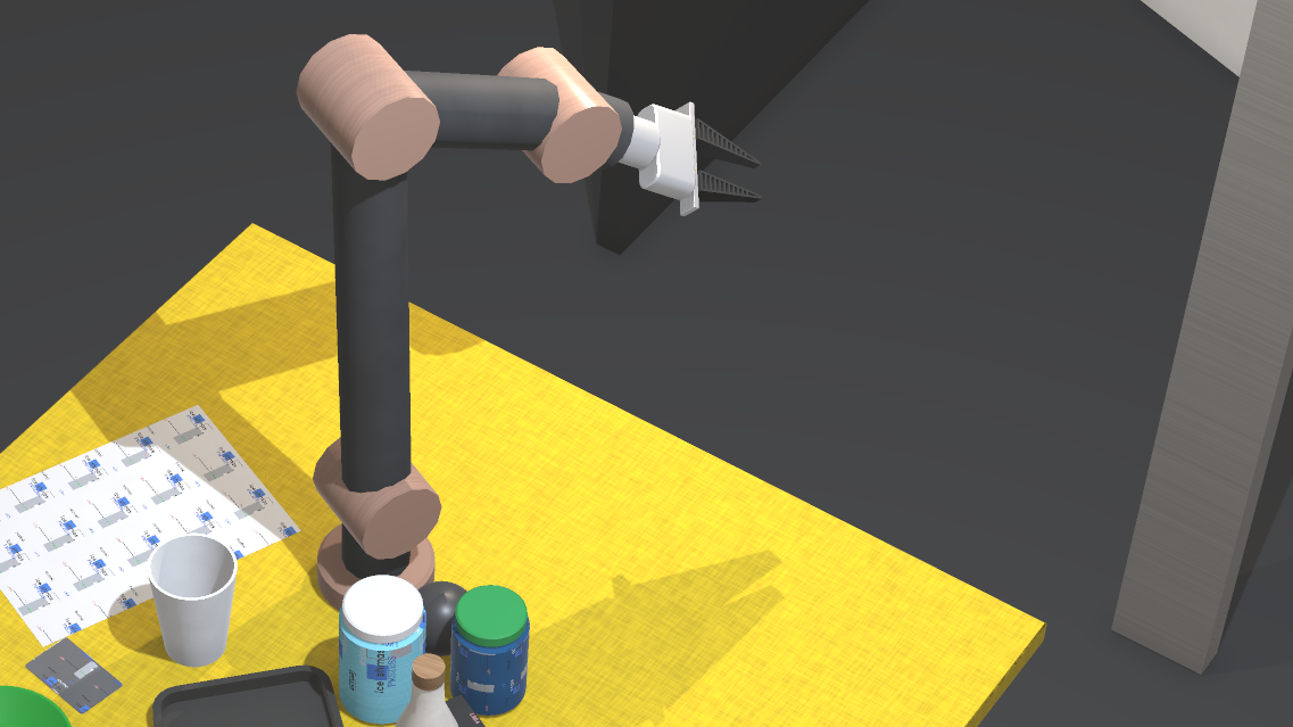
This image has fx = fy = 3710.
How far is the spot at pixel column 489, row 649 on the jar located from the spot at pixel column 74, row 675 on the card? 1.4 ft
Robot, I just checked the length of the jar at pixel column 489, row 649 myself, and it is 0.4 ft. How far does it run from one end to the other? 0.4 ft
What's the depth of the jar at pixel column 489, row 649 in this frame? 10.9 ft
